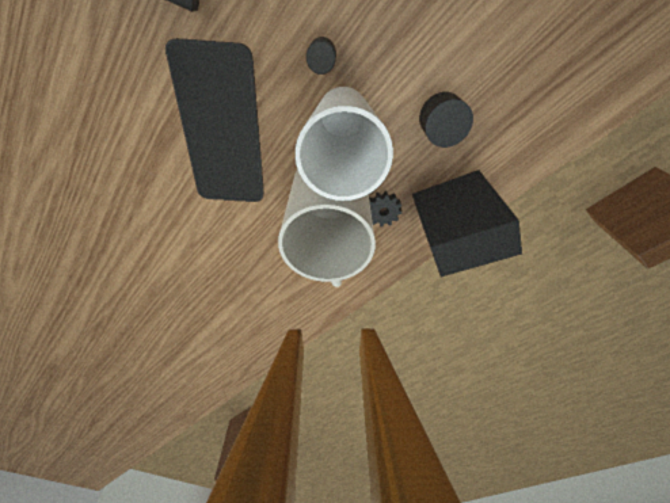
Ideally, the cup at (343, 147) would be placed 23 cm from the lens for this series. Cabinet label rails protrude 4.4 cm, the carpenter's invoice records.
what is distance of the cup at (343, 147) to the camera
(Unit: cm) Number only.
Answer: 28.9
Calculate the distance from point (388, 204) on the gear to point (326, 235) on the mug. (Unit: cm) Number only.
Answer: 7.4
